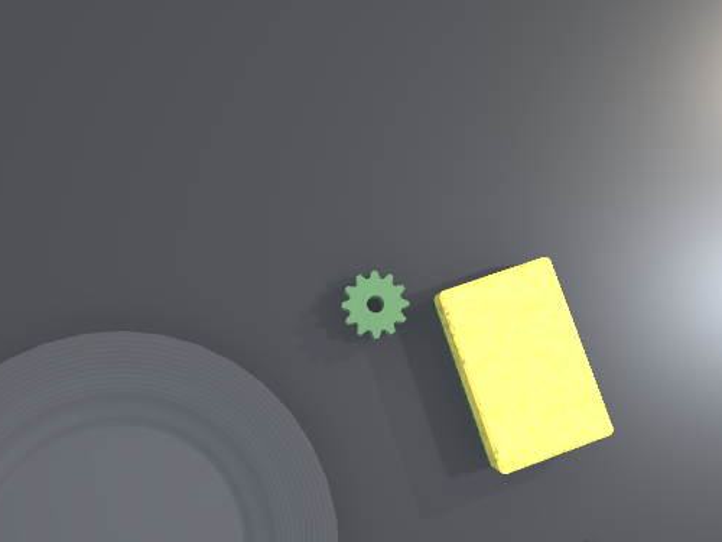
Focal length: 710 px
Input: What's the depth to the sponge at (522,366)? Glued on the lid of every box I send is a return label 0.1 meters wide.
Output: Around 0.373 meters
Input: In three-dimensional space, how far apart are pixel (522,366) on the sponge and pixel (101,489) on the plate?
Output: Around 0.229 meters
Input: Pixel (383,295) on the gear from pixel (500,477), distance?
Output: Around 0.12 meters
